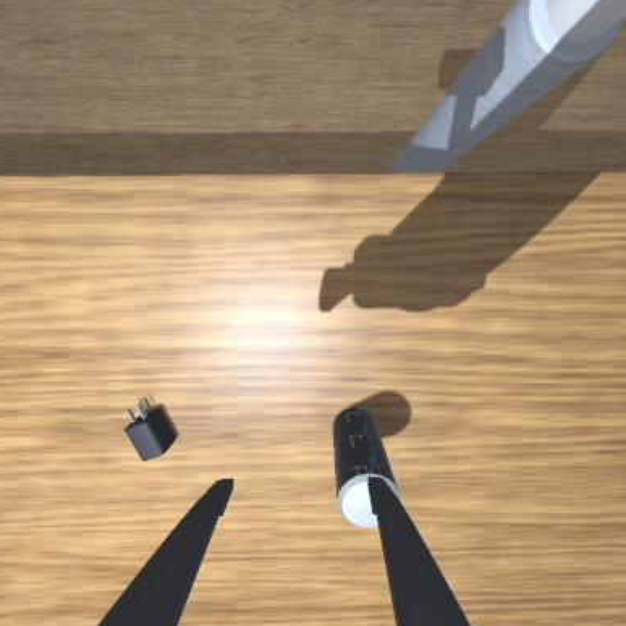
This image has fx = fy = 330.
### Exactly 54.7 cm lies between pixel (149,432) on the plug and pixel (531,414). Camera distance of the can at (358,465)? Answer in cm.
33.8

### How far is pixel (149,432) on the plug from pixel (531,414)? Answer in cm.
54.7

